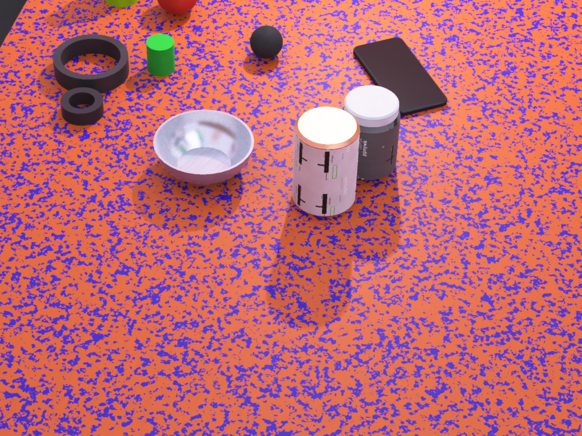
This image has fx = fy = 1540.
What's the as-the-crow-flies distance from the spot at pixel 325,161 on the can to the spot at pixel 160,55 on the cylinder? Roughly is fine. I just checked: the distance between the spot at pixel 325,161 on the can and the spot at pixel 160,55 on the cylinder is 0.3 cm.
0.3 cm can't be right. It looks like about 0.3m.
